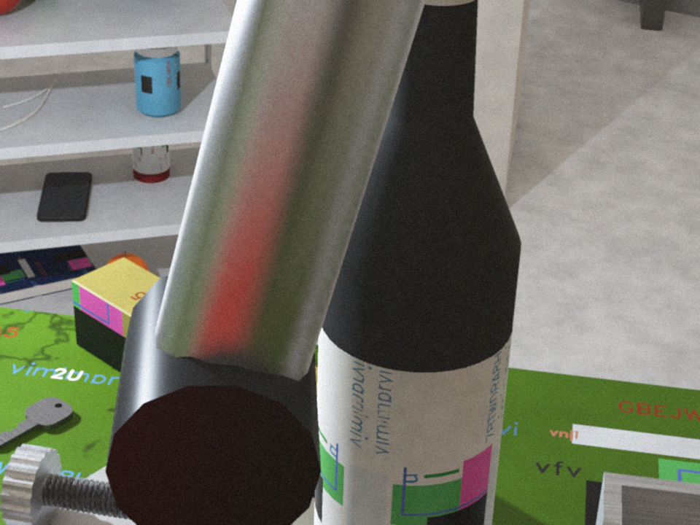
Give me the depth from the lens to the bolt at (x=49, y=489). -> 65.4 cm.
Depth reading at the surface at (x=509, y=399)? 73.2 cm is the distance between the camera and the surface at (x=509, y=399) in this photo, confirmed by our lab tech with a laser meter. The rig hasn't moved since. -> 73.2 cm.
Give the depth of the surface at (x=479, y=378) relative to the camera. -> 50.9 cm.
